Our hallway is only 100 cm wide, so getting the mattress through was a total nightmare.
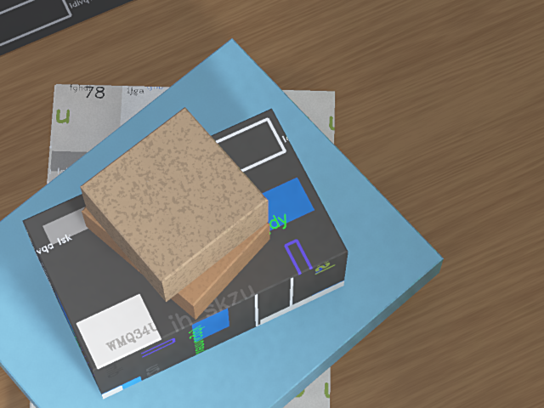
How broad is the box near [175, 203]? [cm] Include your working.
Depth ≈ 79.8 cm
Edge pixels: (119, 247), (230, 159)
Apparent size = sqrt((230 - 119)^2 + (247 - 159)^2) = 142 px
Focal length ≈ 1700 px
Real size = depth * apparent size / focal length = 79.8 * 142 / 1700 = 6.7 cm
